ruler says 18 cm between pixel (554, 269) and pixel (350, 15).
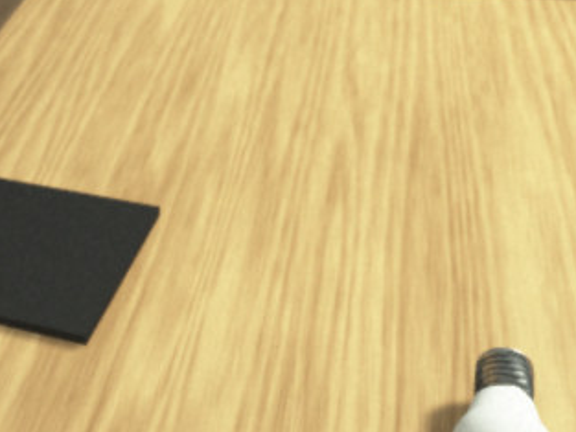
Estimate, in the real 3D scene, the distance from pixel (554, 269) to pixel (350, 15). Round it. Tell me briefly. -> Measured point to point, pixel (554, 269) and pixel (350, 15) are 18 cm apart.
